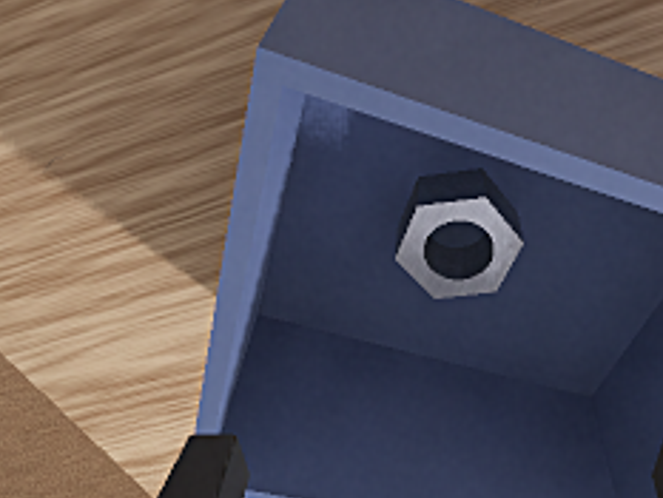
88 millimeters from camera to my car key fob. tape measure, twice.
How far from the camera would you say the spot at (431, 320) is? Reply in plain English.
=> The camera is 268 millimeters from the spot at (431, 320).
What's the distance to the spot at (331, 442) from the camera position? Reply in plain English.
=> That's 232 millimeters.
